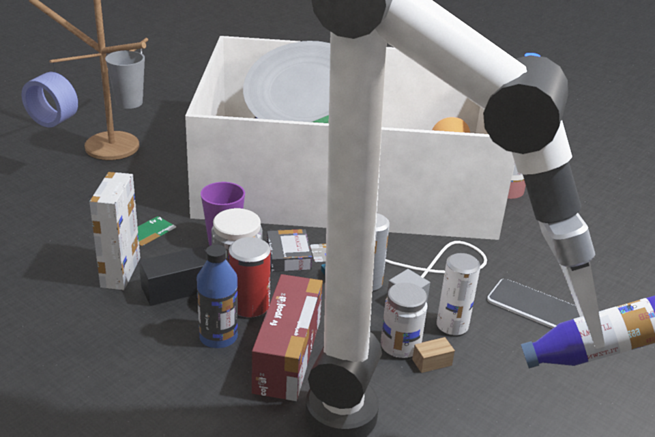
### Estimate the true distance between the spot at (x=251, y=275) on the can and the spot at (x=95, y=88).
roughly 38.7 inches

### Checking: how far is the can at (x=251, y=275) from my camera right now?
roughly 51.1 inches

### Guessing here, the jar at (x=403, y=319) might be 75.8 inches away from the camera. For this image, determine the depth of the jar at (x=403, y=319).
roughly 48.8 inches

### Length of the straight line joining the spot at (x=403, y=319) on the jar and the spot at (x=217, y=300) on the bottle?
roughly 11.2 inches

